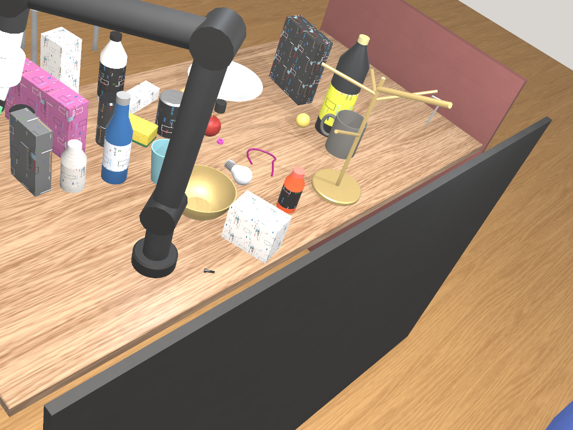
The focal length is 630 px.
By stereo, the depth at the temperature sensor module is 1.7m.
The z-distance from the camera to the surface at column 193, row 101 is 1.043m.
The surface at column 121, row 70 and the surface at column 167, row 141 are 0.277m apart.
